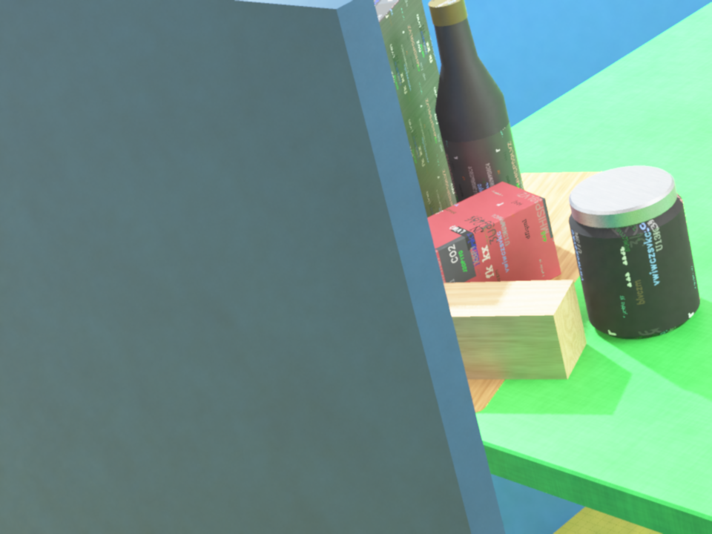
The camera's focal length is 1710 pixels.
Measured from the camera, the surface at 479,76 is 143.6cm away.
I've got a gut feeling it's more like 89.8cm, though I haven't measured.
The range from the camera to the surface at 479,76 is 143.6cm.
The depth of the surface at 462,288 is 133.9cm.
